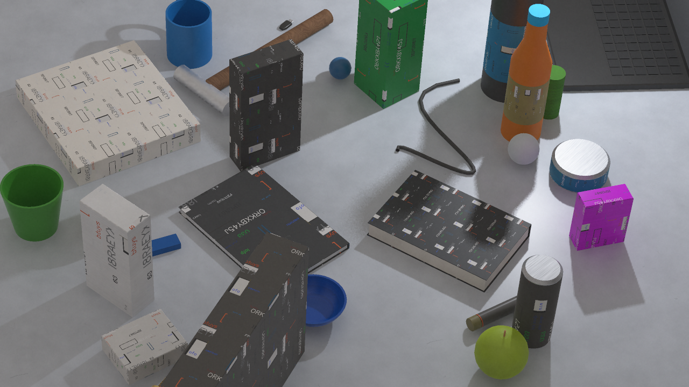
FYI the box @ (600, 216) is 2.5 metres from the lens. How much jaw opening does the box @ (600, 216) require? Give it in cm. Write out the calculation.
Depth = 250.0 cm (given)
Edge pixels: (572, 222), (630, 211)
Size in the image = √((630 - 572)² + (222 - 211)²) = 59 px
Focal length ≈ 1780 px
Actual size = depth × size in the image / focal length = 250.0 × 59 / 1780 = 8.3 cm
